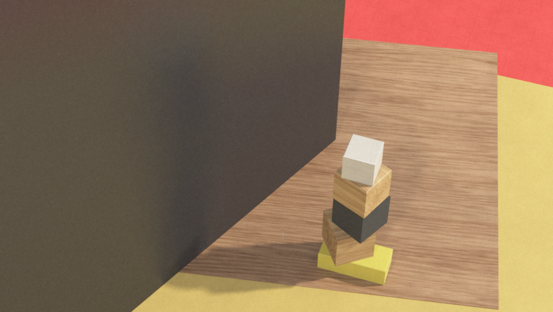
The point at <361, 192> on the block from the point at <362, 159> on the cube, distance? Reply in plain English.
Straight-line distance, the point at <361, 192> on the block to the point at <362, 159> on the cube: 3 centimetres.
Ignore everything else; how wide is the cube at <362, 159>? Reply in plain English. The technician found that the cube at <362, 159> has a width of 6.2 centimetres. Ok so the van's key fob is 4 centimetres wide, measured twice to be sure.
The width of the cube at <362, 159> is 6.2 centimetres.
